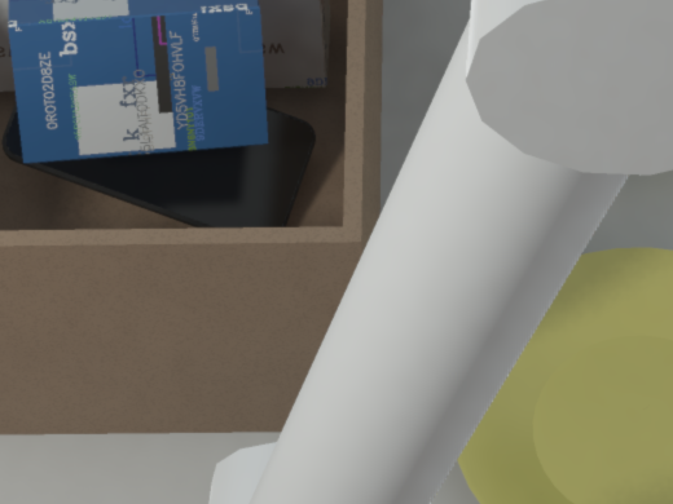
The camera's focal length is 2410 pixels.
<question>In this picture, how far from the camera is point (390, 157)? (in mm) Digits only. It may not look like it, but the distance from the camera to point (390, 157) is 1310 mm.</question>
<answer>1310</answer>
